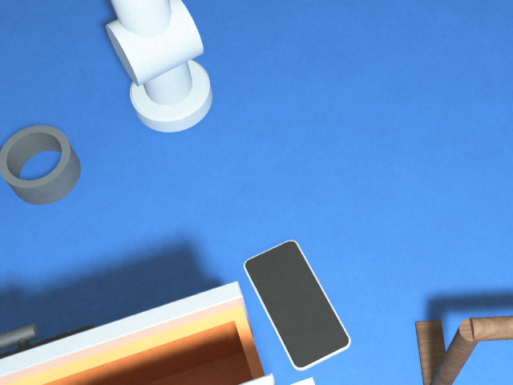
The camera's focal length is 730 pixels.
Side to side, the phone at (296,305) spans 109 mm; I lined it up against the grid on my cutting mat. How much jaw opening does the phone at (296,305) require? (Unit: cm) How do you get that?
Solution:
True size = 10.9 cm, as given
Answer: 10.9 cm
